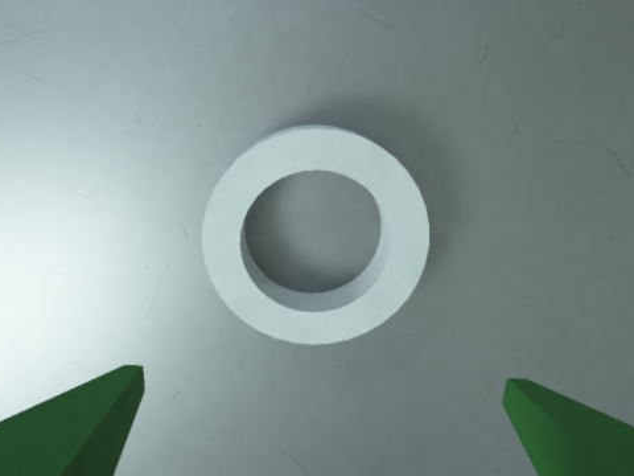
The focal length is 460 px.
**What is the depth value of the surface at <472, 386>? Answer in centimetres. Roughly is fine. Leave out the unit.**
29

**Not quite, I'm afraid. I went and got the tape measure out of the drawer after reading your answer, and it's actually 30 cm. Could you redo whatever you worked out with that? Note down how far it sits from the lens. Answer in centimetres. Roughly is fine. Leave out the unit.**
30

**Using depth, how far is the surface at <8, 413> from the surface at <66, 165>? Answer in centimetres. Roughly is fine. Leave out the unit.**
18

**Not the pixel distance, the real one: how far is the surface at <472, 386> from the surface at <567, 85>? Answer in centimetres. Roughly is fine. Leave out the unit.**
18

